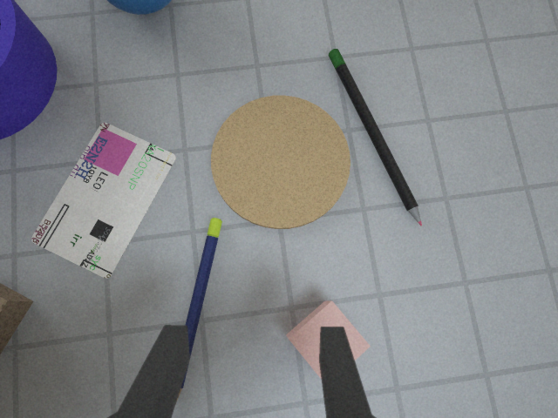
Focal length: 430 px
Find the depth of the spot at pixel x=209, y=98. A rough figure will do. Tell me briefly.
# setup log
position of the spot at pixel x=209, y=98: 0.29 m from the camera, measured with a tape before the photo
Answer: 0.29 m.
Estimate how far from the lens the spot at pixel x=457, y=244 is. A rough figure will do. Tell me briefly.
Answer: 0.27 m.
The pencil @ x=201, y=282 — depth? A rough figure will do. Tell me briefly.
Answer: 0.26 m.
